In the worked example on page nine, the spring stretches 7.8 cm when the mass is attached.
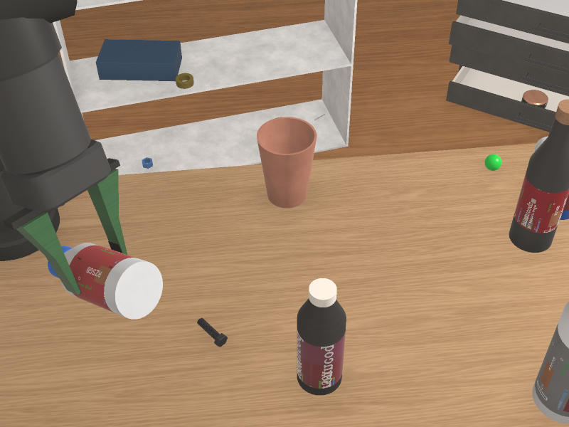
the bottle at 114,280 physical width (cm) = 4.7
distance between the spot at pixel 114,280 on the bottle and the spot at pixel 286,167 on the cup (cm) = 49.4
